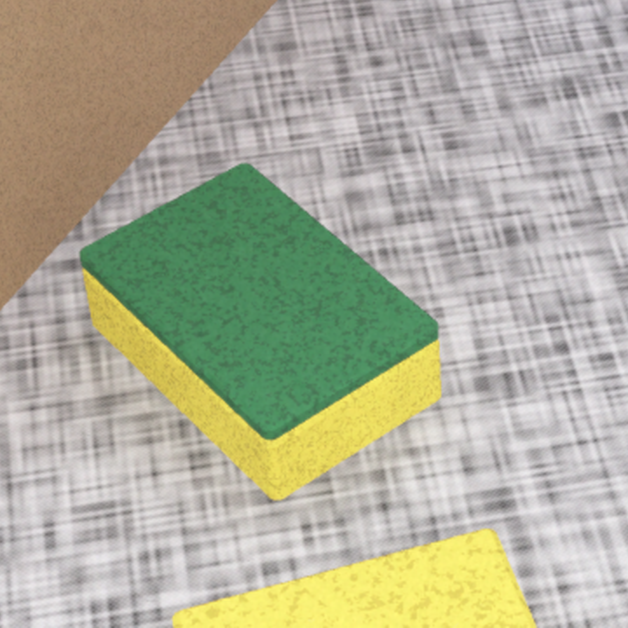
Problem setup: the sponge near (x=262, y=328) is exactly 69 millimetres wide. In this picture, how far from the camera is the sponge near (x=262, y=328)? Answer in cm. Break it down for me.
Real span = 6.9 cm, as given
Edges: (178, 408), (341, 241)
Span in pixels = √((341 − 178)² + (408 − 241)²) = 233 px
Focal length ≈ 2210 px
Distance = focal length × real span ÷ span in pixels = 2210 × 6.9 ÷ 233 = 65.4 cm
